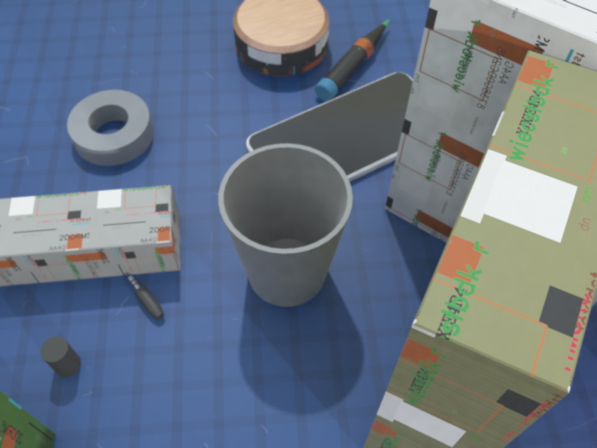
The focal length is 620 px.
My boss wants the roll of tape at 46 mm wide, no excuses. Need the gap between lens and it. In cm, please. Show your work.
Real span ≈ 6.3 cm
Edge pixels: (72, 140), (149, 114)
Apparent span = √((149 − 72)² + (140 − 114)²) = 81 px
Depth = focal length × real span ÷ apparent span = 620 × 6.3 ÷ 81 = 48.2 cm
